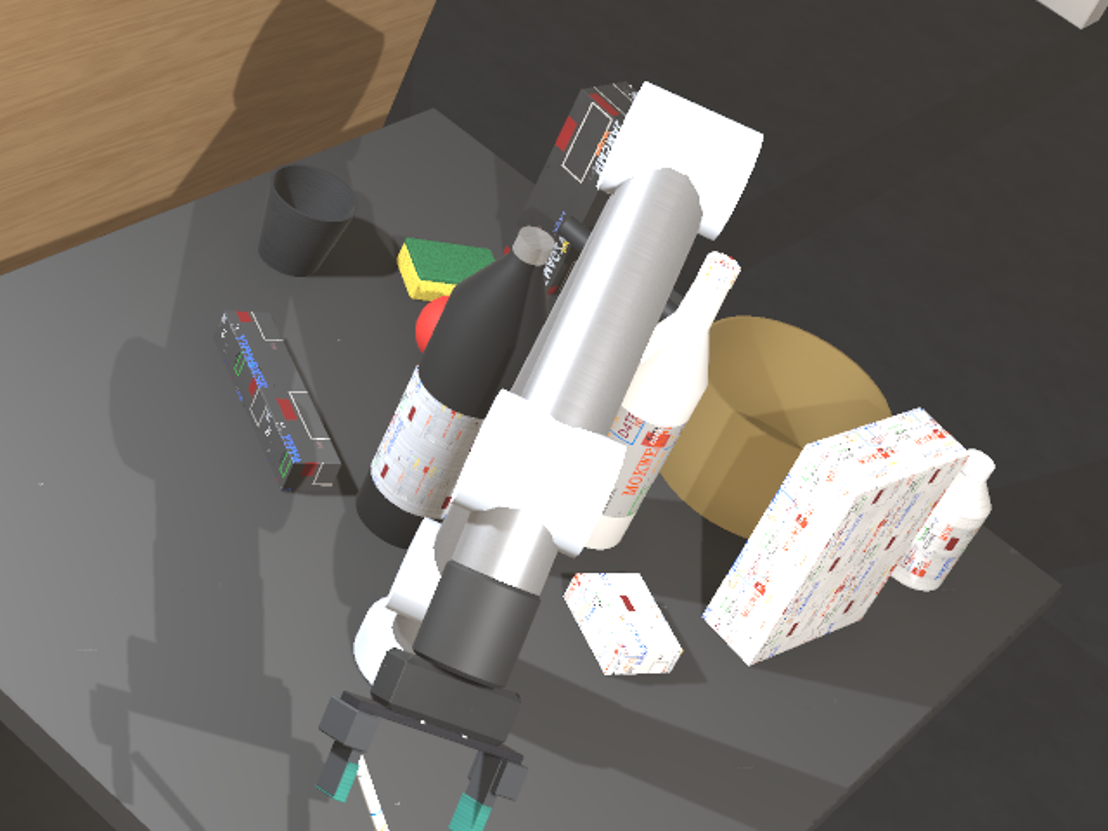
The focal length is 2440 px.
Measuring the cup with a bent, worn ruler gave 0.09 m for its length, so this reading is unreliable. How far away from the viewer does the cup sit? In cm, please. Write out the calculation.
Physical size ≈ 10.8 cm
Opposite edges: (267, 262), (328, 171)
Size in pixels = sqrt((328 - 267)^2 + (262 - 171)^2) = 110 px
Depth = focal length * physical size / size in pixels = 2440 * 10.8 / 110 = 239.6 cm
